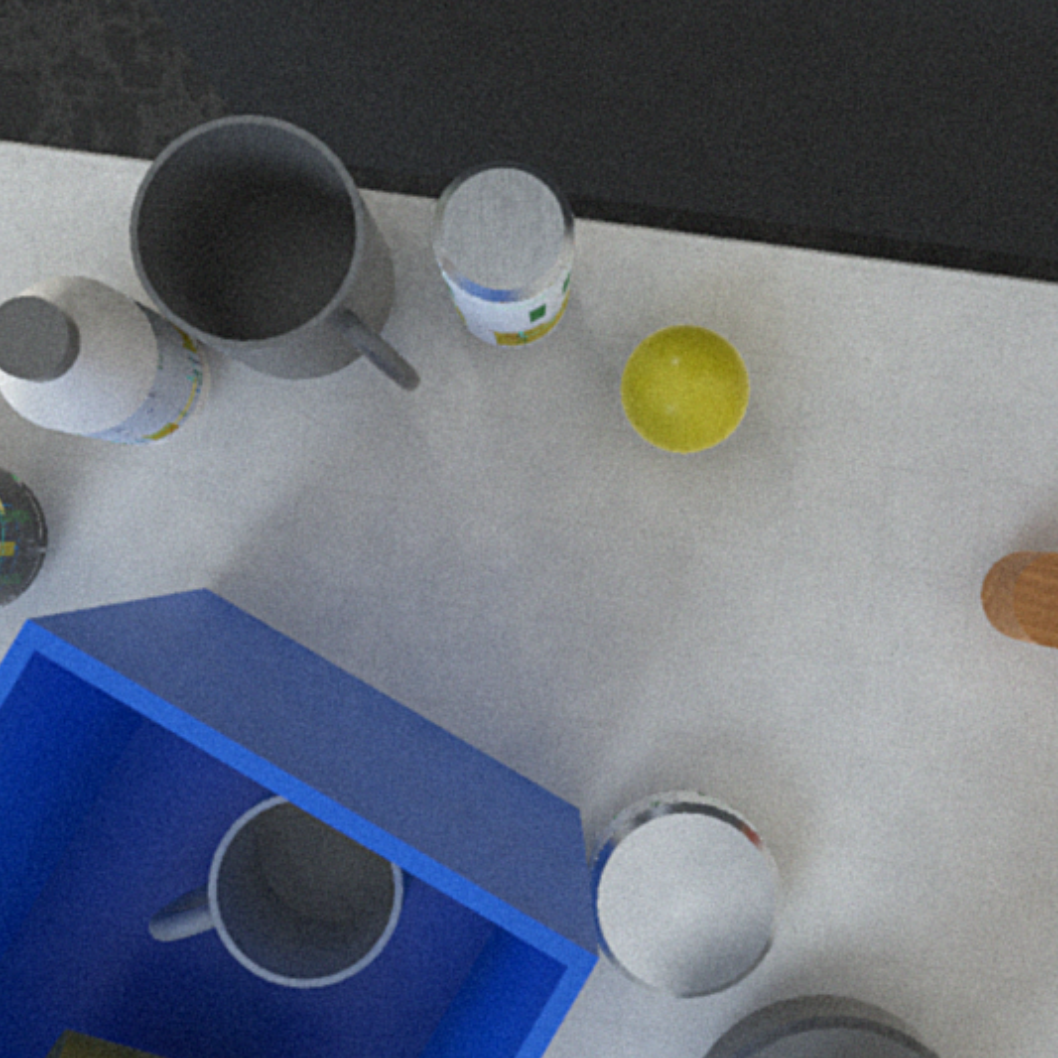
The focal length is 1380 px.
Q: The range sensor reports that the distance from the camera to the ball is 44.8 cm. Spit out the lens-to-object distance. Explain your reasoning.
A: Depth = 44.8 cm (as stated)
No estimate is needed, so the answer is 44.8 cm.
